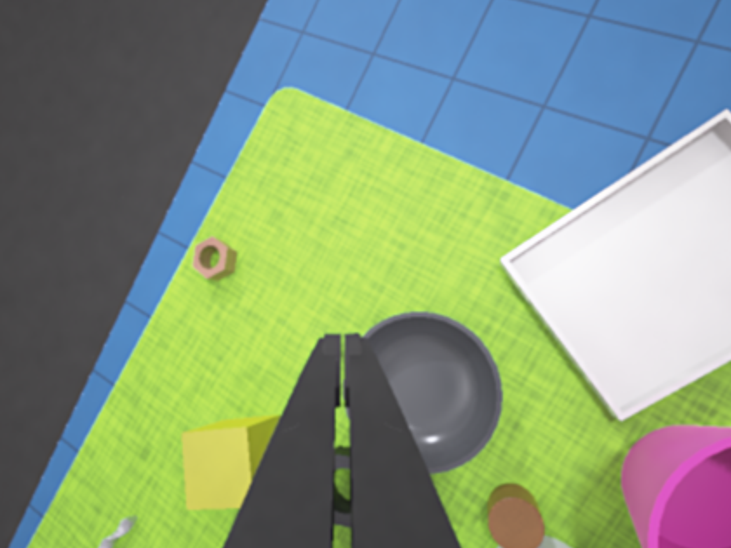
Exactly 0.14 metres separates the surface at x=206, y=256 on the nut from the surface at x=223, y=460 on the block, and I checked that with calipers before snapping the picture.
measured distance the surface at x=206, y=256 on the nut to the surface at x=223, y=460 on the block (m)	0.14
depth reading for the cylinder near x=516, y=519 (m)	0.215
